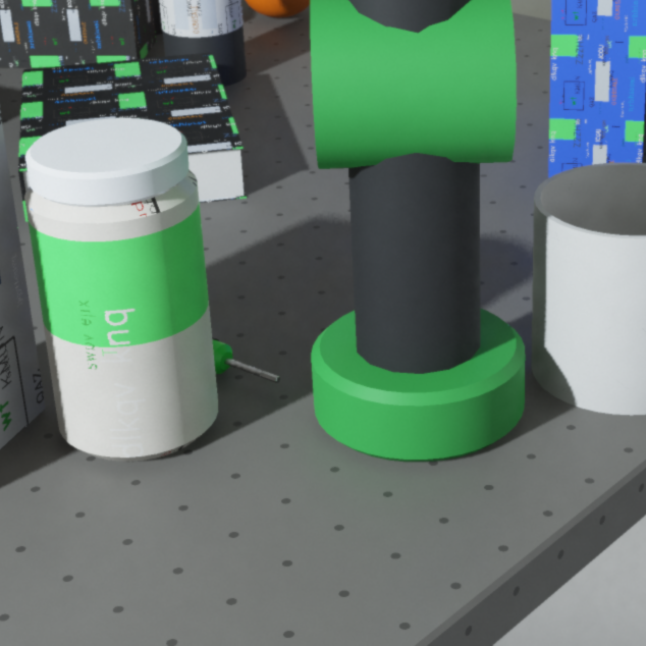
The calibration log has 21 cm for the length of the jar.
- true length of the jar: 21 cm
